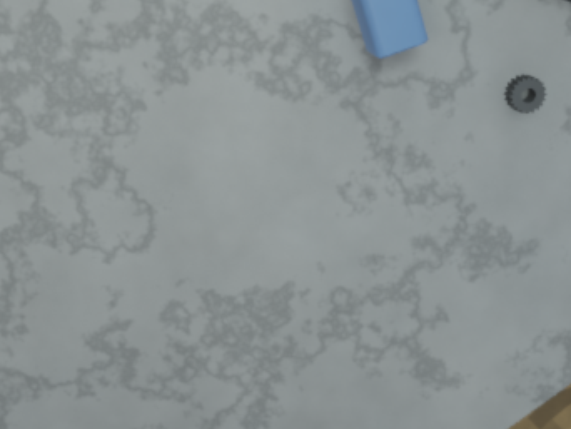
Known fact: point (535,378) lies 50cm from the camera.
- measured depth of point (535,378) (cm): 50
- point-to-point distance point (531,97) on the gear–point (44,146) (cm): 27.4
